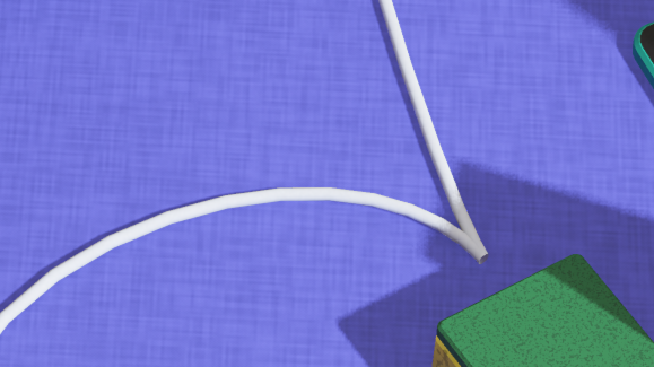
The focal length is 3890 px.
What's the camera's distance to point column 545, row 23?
4.6 feet.
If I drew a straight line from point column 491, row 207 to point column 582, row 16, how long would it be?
0.3 feet.
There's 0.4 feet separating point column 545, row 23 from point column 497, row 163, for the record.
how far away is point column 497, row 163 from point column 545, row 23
0.4 feet.
